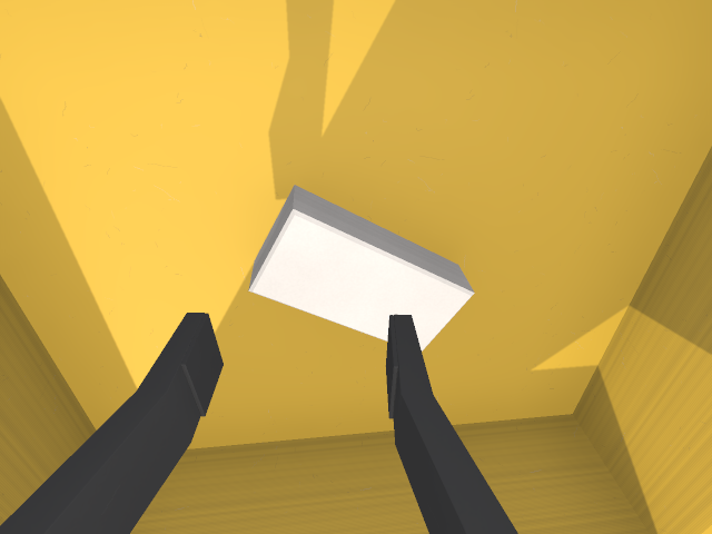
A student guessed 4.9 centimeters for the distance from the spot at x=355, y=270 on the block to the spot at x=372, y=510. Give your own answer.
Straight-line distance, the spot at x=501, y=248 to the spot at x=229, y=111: 10.3 centimeters.
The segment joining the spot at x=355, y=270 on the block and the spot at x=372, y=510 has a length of 11.8 centimeters.
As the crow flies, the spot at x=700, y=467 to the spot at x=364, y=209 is 15.2 centimeters.
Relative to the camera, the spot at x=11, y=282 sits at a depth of 13.3 centimeters.
